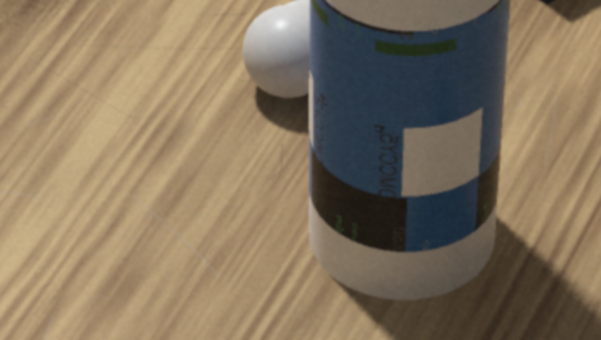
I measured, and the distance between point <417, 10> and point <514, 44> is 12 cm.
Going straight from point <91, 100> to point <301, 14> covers 5 cm.
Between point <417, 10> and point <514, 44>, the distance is 12 cm.
